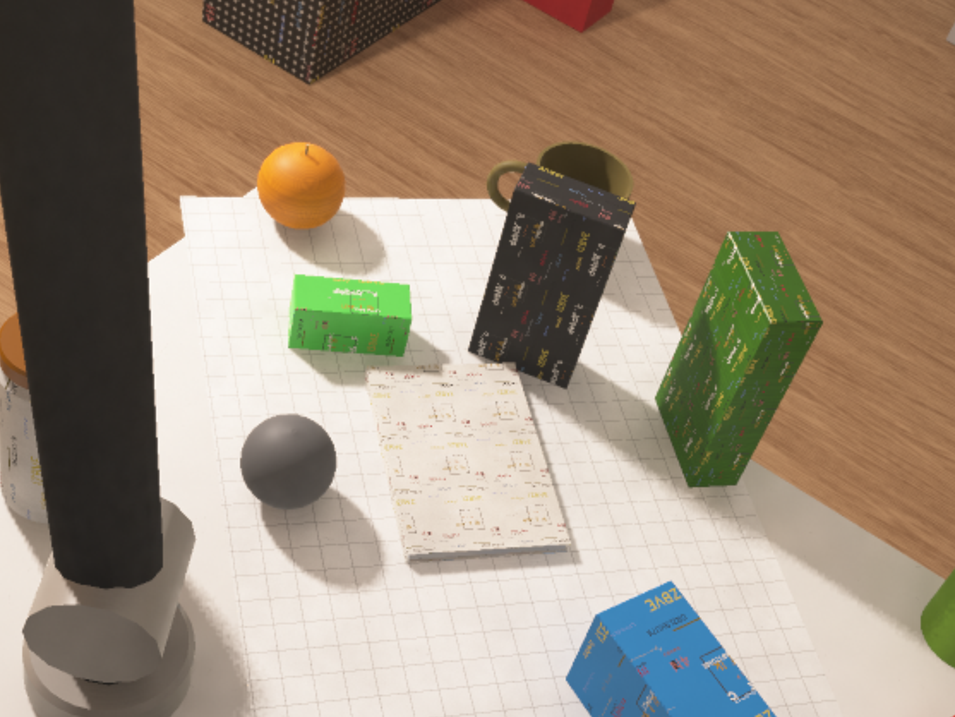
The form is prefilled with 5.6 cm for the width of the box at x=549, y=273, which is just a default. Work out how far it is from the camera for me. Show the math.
Real span ≈ 8.4 cm
Opposite edges: (496, 256), (601, 295)
Span in the image = √((601 - 496)² + (295 - 256)²) = 112 px
Focal length ≈ 1440 px
Distance from the camera = focal length · real span / span in the image = 1440 · 8.4 / 112 = 108.0 cm
